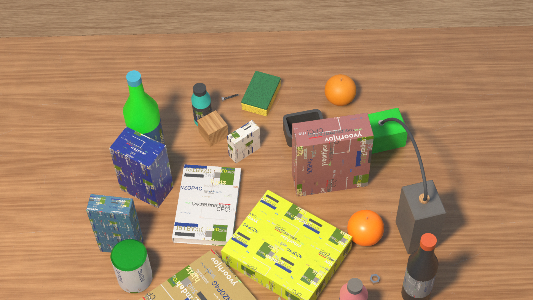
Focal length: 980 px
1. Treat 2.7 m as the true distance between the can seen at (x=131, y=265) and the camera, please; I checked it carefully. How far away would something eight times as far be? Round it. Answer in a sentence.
That comes to 21.6 m.
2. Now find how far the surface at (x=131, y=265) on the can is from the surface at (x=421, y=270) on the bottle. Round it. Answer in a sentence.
It comes to 0.8 m.
